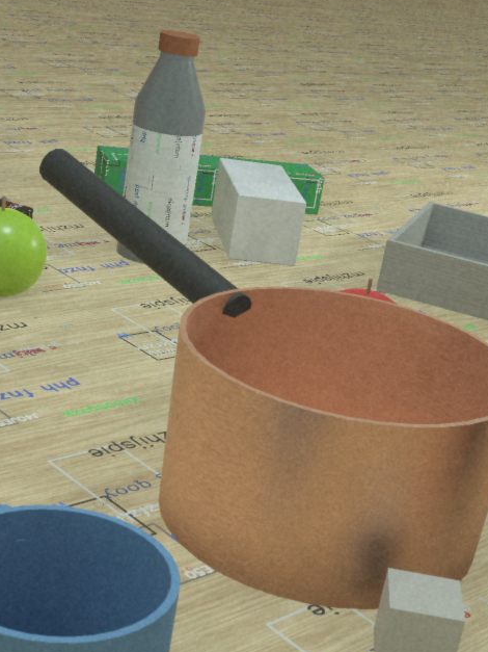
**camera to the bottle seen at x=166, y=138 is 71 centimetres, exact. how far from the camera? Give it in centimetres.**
71 centimeters

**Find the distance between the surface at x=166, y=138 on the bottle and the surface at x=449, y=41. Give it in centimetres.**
147.8 centimeters

